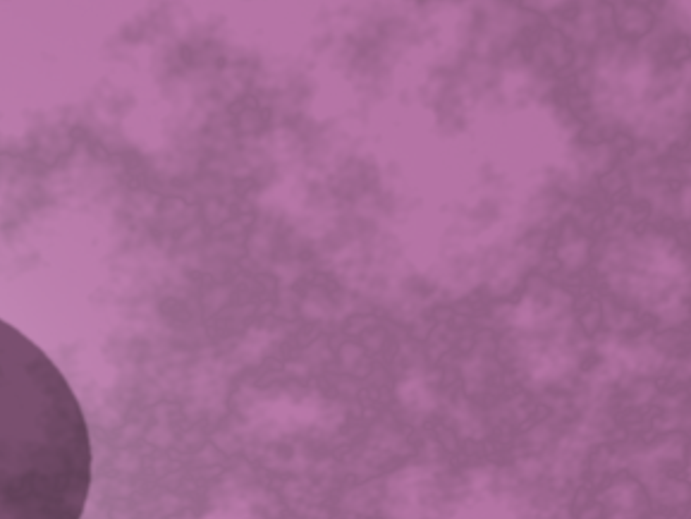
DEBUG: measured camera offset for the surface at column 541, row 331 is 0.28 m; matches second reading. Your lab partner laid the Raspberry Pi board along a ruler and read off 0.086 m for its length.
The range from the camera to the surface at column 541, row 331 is 0.28 m.
